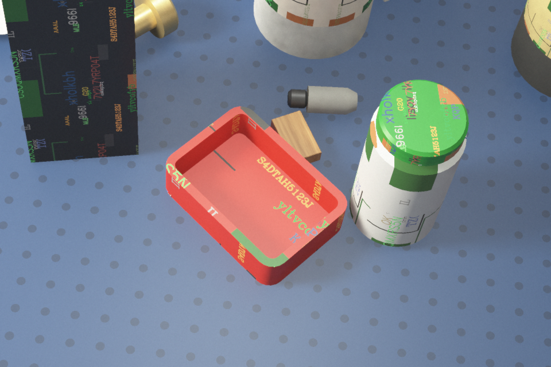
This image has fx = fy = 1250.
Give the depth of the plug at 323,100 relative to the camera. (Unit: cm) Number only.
89
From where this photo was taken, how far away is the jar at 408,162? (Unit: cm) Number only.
76
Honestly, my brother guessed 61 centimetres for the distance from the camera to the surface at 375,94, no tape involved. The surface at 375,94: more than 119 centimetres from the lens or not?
nope
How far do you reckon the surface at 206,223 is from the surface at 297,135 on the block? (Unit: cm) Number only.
10
